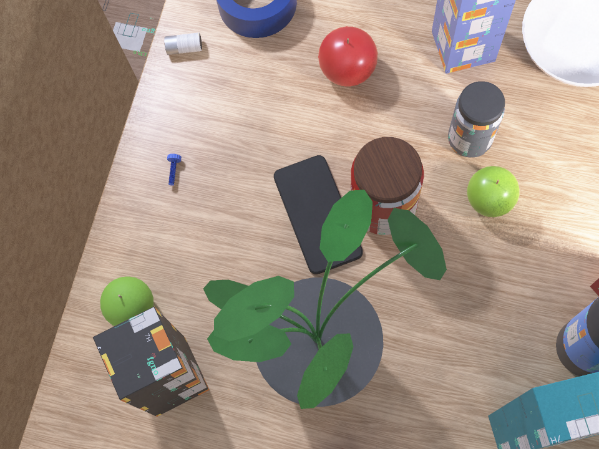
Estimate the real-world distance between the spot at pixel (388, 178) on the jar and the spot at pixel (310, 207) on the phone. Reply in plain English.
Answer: Roughly 0.162 m.
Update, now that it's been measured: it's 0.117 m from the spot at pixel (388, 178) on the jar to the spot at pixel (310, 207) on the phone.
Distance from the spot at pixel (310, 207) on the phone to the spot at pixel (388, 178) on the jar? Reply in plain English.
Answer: 0.117 m
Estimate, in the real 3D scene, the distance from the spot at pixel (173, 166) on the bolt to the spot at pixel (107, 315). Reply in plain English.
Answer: It comes to 0.163 m.
